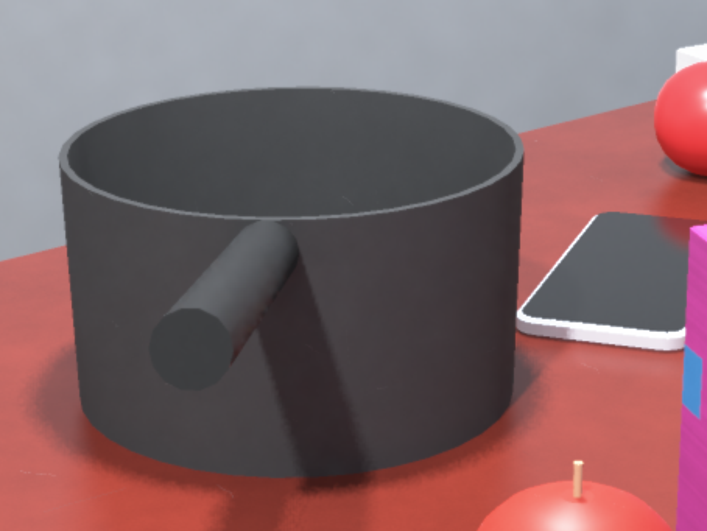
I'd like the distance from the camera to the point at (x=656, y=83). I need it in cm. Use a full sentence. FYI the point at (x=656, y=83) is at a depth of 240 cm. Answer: Measured from the camera, the point at (x=656, y=83) is 240 cm away.
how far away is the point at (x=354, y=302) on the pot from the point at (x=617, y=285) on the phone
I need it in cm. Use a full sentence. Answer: In the real scene, the point at (x=617, y=285) on the phone and the point at (x=354, y=302) on the pot are separated by 14.8 cm, point to point.
